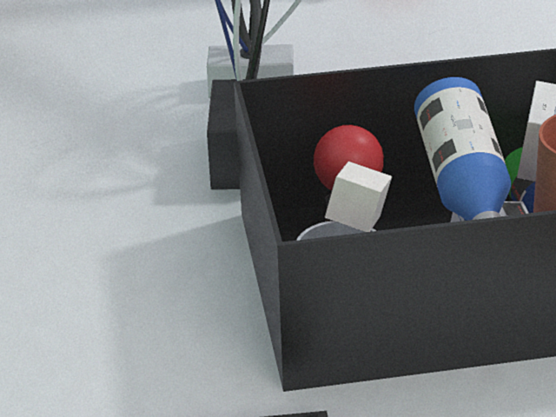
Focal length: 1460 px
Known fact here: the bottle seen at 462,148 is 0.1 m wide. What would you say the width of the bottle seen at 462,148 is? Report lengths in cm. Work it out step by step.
True size ≈ 10.0 cm (as stated)
No estimate is needed, so the answer is 10.0 cm.
